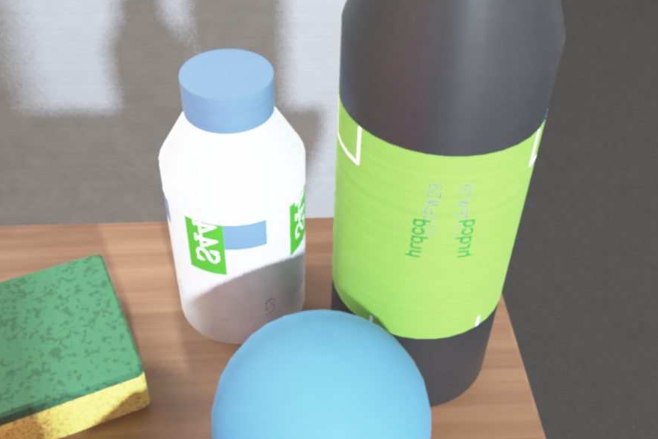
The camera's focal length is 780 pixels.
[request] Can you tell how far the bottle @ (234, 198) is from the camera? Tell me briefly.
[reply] Roughly 25.1 centimeters.
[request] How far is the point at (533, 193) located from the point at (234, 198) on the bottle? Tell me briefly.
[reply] Looks like 162.1 centimeters.
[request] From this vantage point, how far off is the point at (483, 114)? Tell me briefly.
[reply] Depth: 19.5 centimeters.
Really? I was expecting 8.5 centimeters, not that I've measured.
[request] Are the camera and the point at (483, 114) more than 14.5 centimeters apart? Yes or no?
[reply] Yes
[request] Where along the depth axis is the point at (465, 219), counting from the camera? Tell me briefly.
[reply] 21.9 centimeters.
